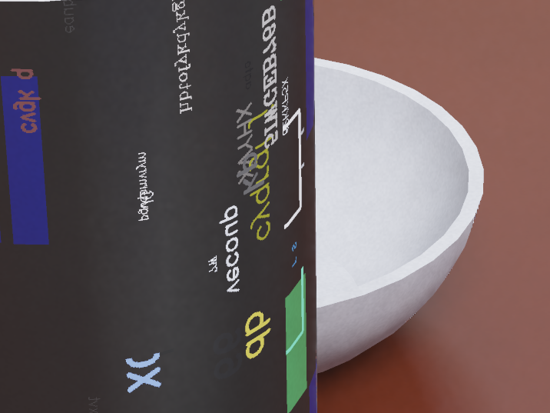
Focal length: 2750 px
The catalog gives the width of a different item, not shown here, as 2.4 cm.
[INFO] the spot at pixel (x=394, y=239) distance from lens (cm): 58
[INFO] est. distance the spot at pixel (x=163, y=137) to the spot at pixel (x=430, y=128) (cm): 20
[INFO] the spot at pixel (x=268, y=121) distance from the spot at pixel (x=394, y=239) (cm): 18
